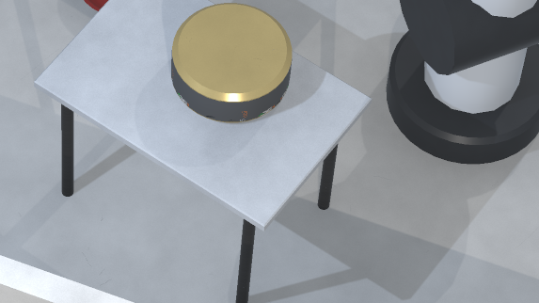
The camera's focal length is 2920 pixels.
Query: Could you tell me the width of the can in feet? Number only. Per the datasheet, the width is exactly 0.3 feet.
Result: 0.3
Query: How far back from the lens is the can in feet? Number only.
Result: 7.3
